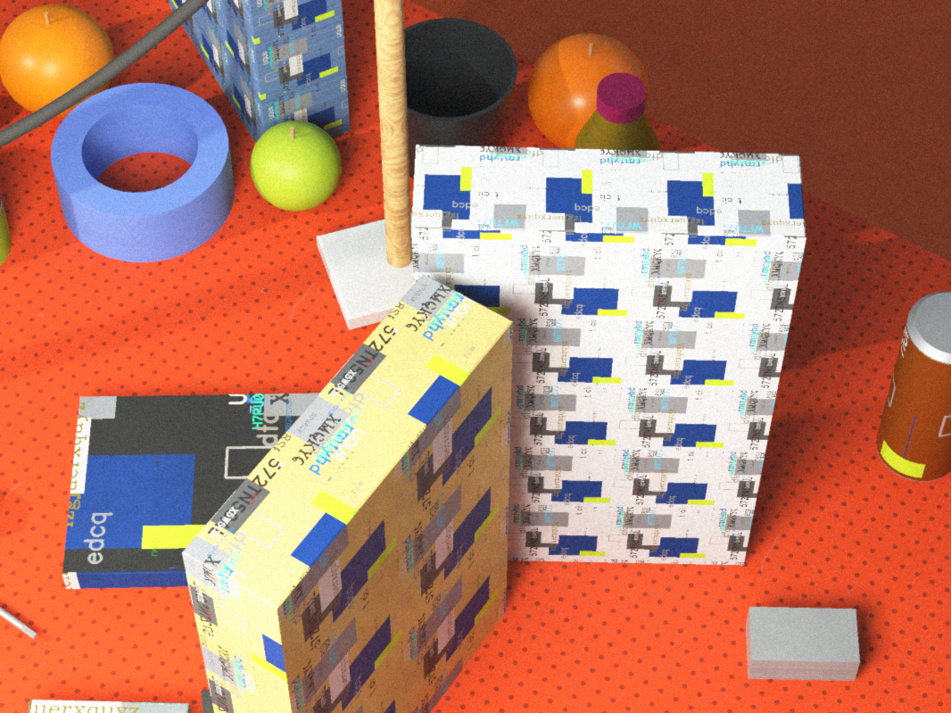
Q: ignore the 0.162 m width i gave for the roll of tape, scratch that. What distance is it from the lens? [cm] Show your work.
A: Physical span ≈ 11.3 cm
Edges: (57, 187), (230, 158)
Apparent span = √((230 − 57)² + (187 − 158)²) = 175 px
Focal length ≈ 2270 px
Depth = focal length × physical span ÷ apparent span = 2270 × 11.3 ÷ 175 = 146.6 cm
